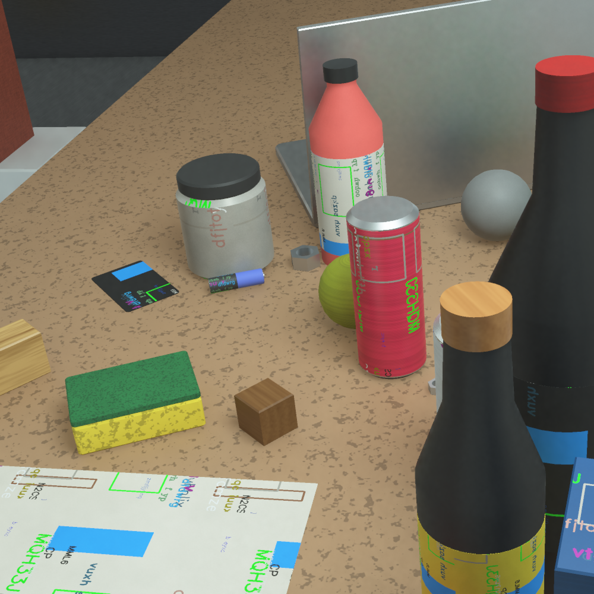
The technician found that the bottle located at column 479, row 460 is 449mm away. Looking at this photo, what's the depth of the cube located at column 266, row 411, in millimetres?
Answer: 725mm
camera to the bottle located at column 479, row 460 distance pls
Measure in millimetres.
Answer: 449mm
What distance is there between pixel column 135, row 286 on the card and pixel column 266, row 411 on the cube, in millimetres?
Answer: 290mm
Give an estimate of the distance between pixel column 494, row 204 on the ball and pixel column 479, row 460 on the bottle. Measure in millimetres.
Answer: 515mm
